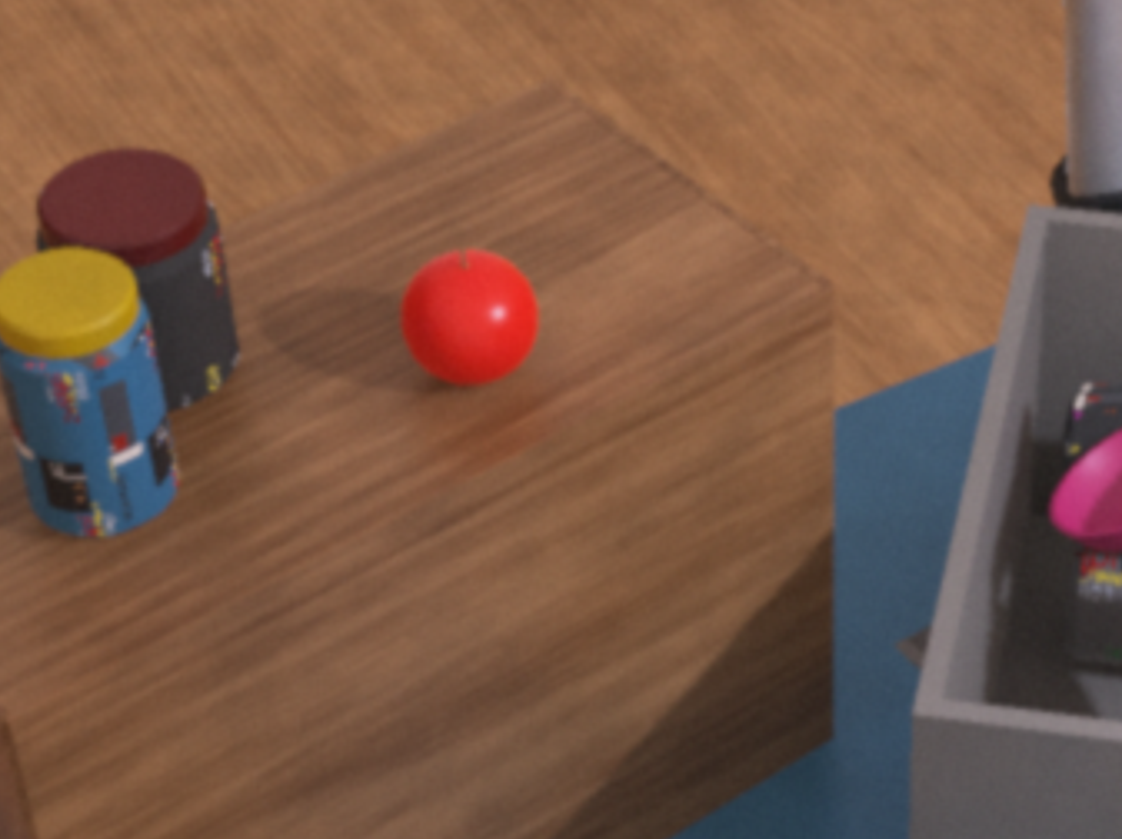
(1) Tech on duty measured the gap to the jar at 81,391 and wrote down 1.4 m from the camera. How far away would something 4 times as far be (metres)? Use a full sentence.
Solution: Going by the figure you gave, it's 5.6 m.
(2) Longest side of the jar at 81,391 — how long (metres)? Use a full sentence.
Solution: The overall length of the jar at 81,391 works out to 0.13 m.
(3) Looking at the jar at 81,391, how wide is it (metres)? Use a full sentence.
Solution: For the jar at 81,391, the width is 0.07 m.
